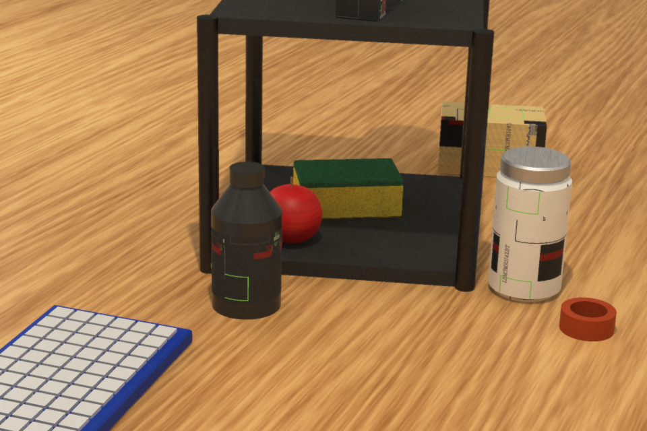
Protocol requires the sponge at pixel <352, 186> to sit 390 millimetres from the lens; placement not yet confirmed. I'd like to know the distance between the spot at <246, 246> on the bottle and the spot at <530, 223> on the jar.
251 millimetres

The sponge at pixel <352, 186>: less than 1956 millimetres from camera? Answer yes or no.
Yes

